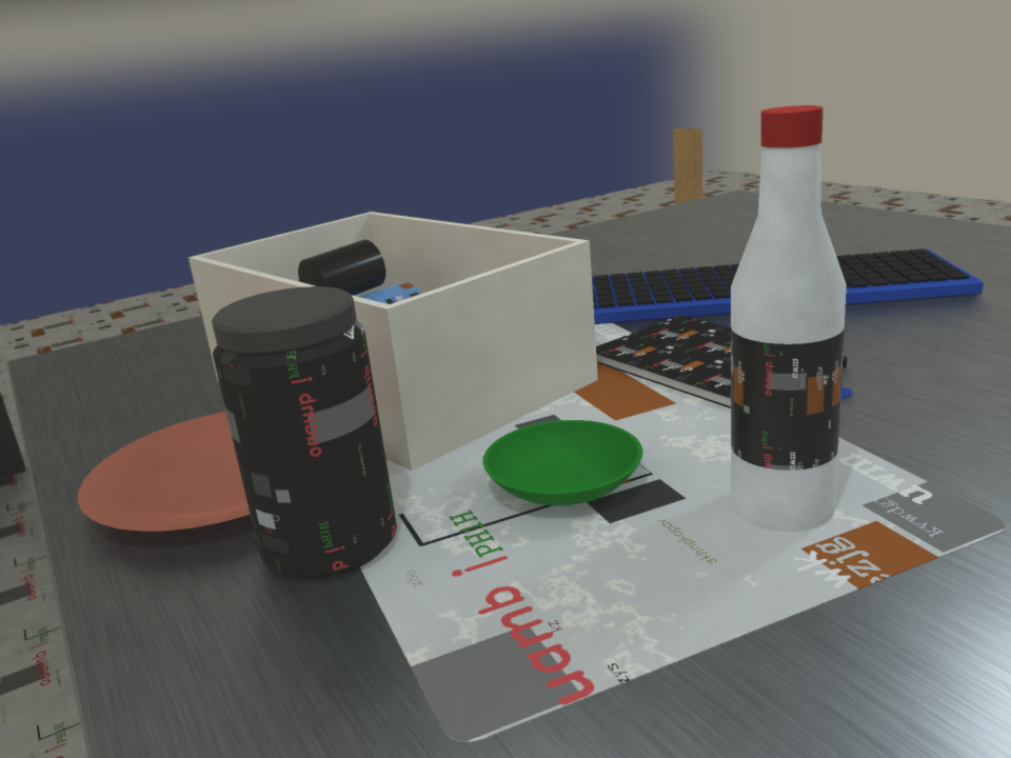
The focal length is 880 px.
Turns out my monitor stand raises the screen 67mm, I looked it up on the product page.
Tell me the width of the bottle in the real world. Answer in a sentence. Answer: It measures about 58mm.
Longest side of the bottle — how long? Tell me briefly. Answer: Looks like 233mm.
